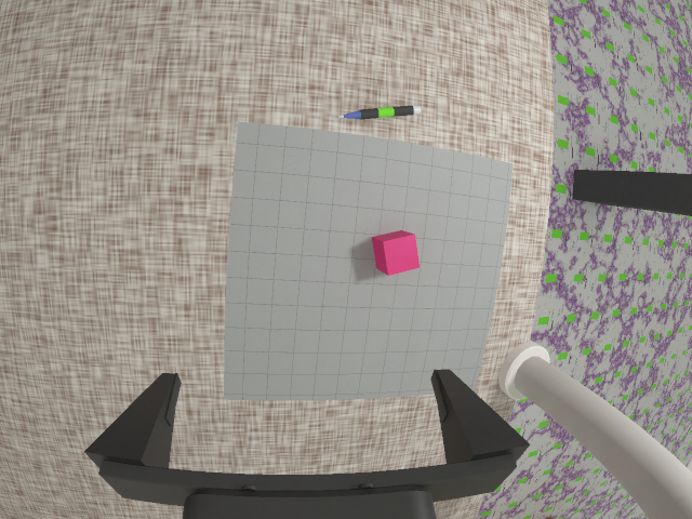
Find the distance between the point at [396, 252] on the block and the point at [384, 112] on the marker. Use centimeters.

15.5 centimeters.

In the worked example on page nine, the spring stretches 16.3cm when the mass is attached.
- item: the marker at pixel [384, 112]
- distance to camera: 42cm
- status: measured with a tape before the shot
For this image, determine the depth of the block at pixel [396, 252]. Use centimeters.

42.4 centimeters.

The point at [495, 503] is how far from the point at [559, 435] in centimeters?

53.3 centimeters.

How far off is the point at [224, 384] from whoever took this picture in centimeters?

44 centimeters.

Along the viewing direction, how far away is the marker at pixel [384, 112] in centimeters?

42 centimeters.

